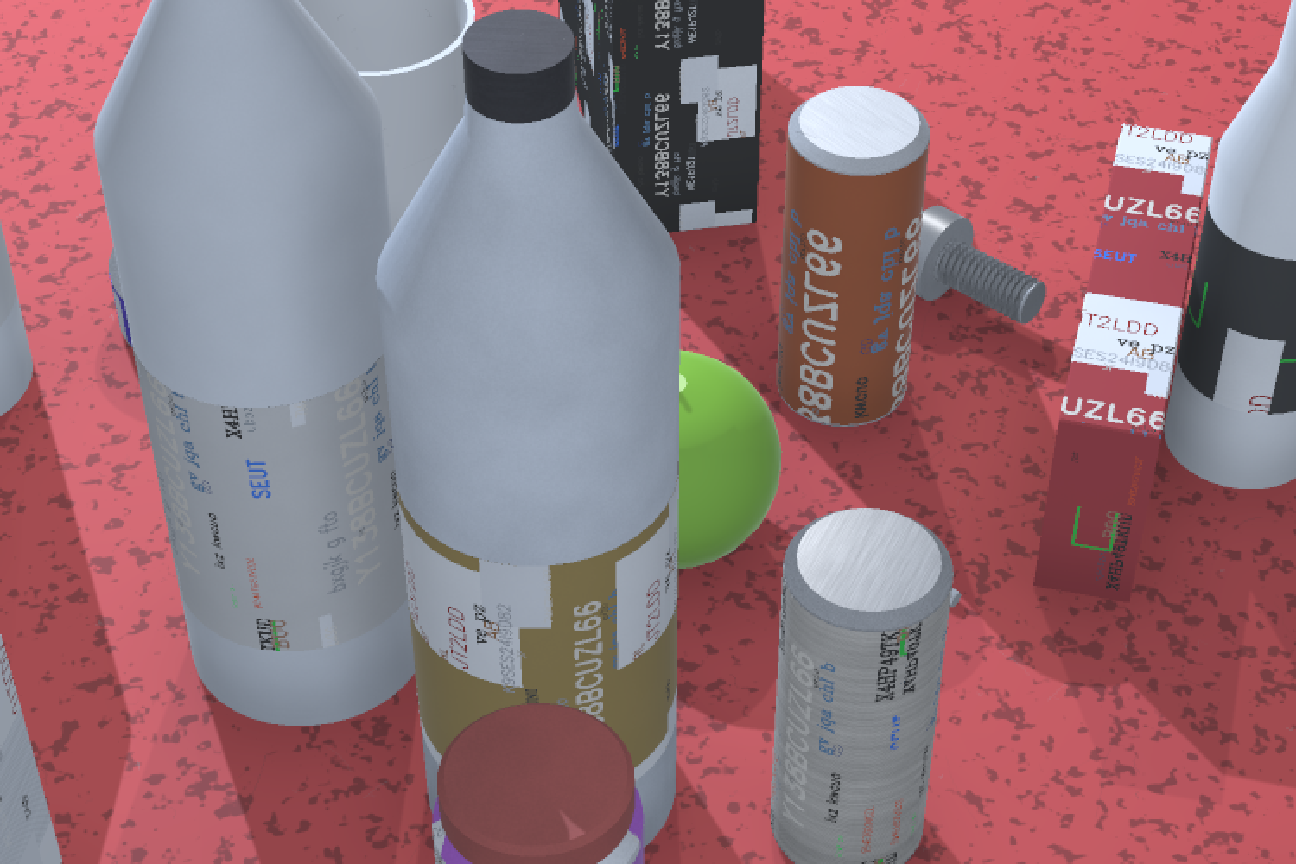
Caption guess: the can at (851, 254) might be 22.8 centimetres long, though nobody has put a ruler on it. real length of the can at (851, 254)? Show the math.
Depth: about 99.8 cm
Opposite edges: (845, 426), (860, 86)
Size in the image = sqrt((860 - 845)^2 + (426 - 86)^2) = 340 px
Focal length: about 2570 px
True size = depth * size in the image / focal length = 99.8 * 340 / 2570 = 13.2 cm
